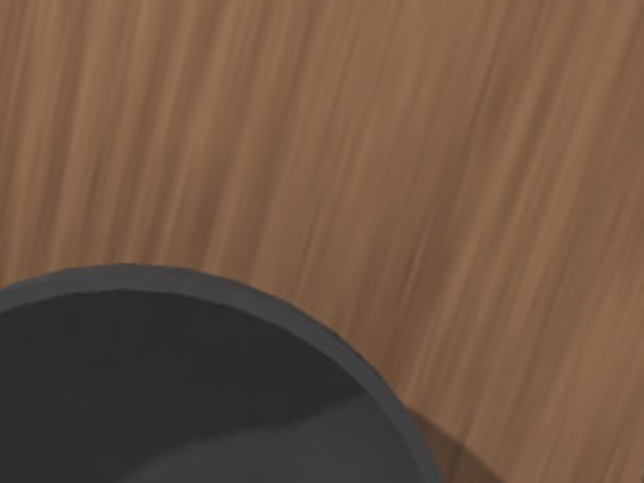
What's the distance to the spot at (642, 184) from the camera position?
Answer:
about 22.4 centimeters
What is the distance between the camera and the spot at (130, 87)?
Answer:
about 21.3 centimeters
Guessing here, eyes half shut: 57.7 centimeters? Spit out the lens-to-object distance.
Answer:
about 21.3 centimeters
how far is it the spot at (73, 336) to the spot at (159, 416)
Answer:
about 2.3 centimeters
